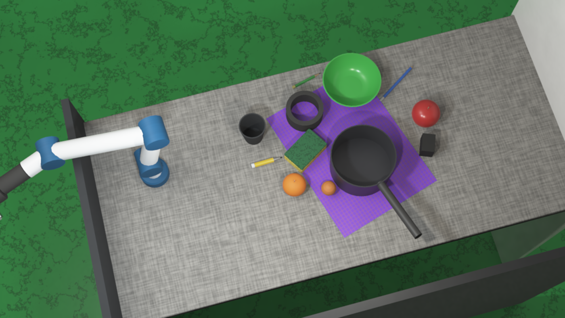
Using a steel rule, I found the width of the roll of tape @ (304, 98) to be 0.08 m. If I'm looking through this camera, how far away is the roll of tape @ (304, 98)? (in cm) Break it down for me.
Actual size = 8.0 cm (as stated)
Edges: (285, 111), (323, 111)
Apparent size = 323 - 285 = 38 px
Focal length ≈ 790 px
Distance = focal length · actual size / apparent size = 790 · 8.0 / 38 = 166.3 cm
